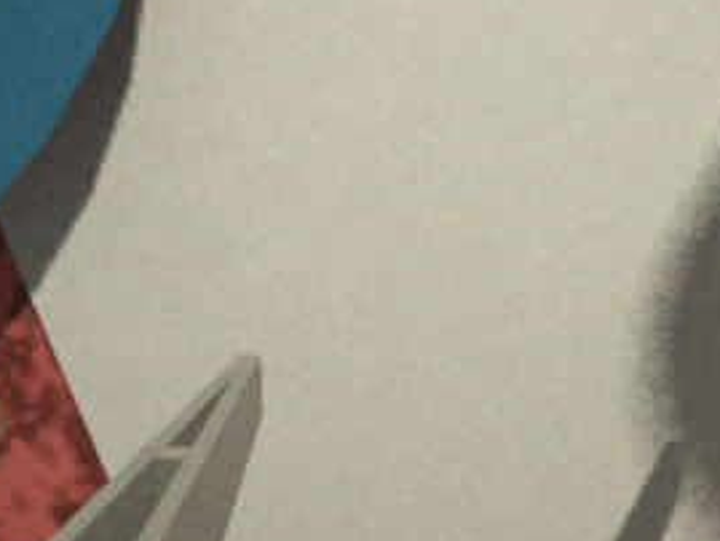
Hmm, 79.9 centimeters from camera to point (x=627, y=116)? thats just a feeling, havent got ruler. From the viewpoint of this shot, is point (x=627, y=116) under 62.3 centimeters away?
yes

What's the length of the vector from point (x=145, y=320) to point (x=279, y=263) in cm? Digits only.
2.3

